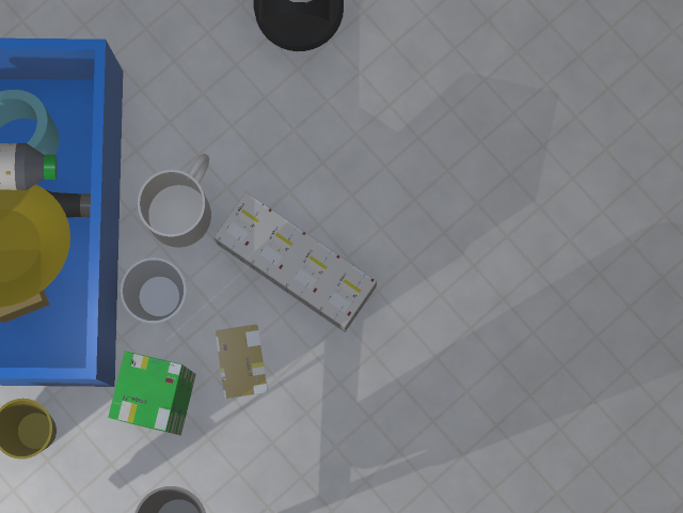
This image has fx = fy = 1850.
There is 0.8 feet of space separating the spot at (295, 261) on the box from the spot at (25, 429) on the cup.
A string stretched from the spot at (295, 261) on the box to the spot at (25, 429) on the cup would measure 0.8 feet.
